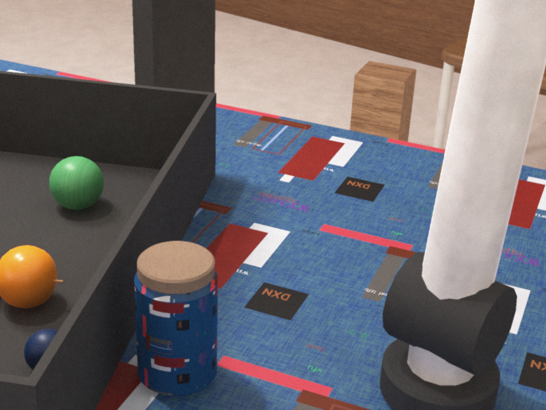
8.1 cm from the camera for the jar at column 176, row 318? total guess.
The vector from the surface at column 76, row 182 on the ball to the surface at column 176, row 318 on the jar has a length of 36.3 cm.
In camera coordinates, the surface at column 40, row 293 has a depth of 94.5 cm.
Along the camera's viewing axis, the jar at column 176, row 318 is 81.4 cm out.
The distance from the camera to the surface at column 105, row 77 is 337.7 cm.
